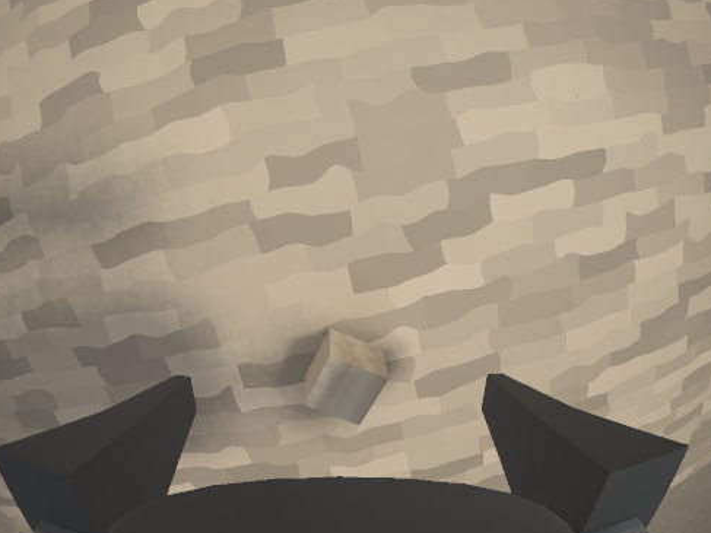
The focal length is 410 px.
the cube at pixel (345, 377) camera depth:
12.1 centimeters
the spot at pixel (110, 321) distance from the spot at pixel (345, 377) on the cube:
9 centimeters
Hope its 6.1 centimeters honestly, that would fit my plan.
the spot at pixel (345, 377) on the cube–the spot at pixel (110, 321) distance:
9 centimeters
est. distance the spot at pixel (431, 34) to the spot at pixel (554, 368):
13.1 centimeters
